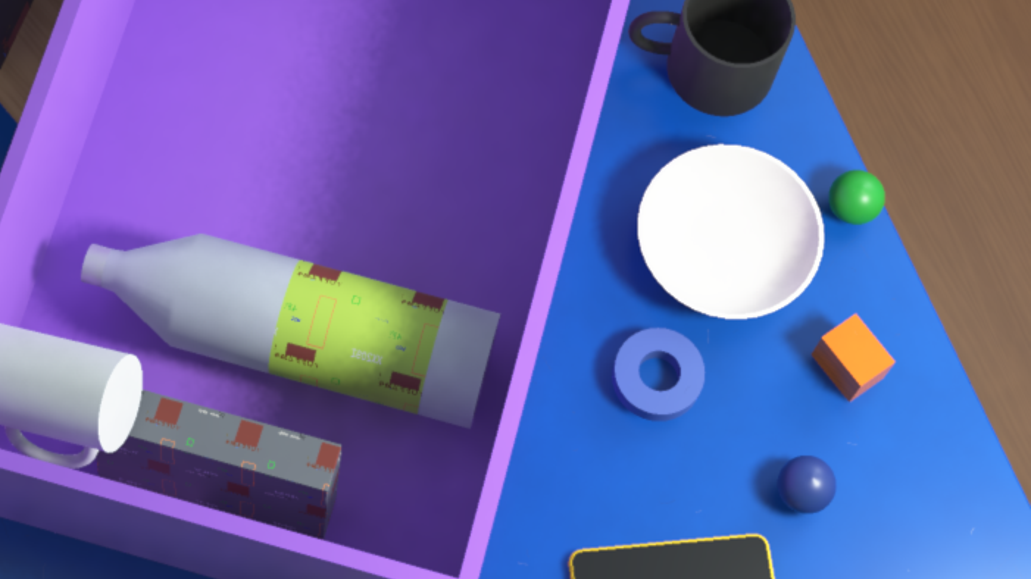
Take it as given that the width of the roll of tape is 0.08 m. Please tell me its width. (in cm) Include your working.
Real span = 8.0 cm (given)
No estimate is needed, so the answer is 8.0 cm.
